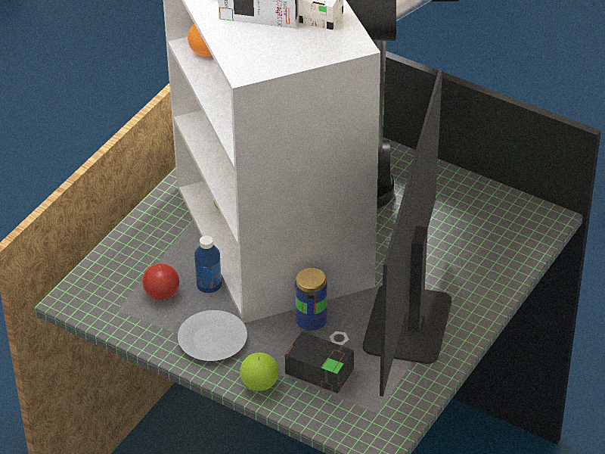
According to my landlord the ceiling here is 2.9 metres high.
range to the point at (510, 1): 6.4 metres.
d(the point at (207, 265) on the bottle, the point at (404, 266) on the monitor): 0.51 metres.
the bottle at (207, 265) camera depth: 4.15 metres.
